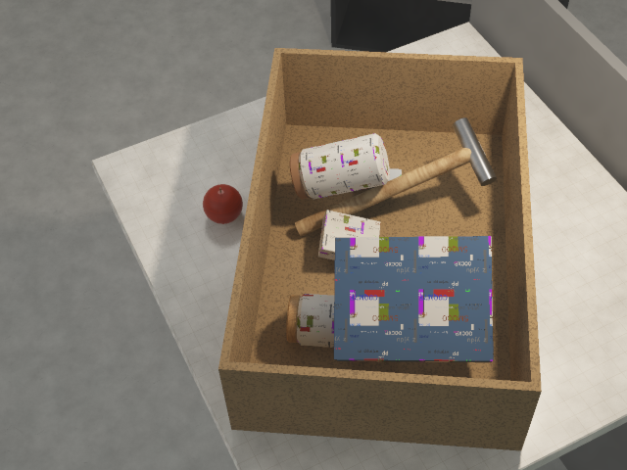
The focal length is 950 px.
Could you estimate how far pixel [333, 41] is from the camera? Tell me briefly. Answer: Around 3.15 m.
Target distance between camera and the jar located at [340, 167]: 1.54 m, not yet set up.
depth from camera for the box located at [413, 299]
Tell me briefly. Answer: Estimated at 1.29 m.
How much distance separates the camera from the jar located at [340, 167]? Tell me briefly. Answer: Depth: 1.45 m.
